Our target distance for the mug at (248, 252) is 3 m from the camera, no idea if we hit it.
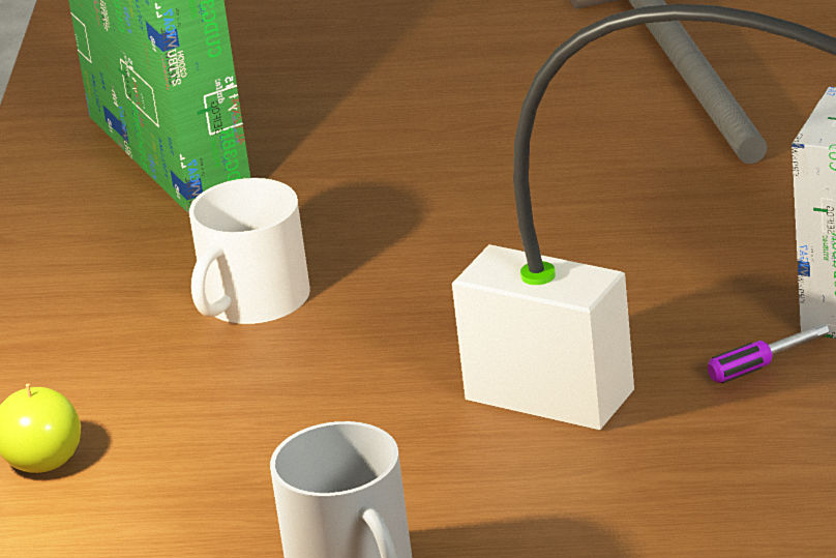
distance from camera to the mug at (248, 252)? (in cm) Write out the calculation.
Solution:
Real size ≈ 8.5 cm
Endpoints: (196, 258), (302, 243)
Apparent size = √((302 - 196)² + (258 - 243)²) = 107 px
Focal length ≈ 3460 px
Depth = focal length × real size / apparent size = 3460 × 8.5 / 107 = 274.9 cm
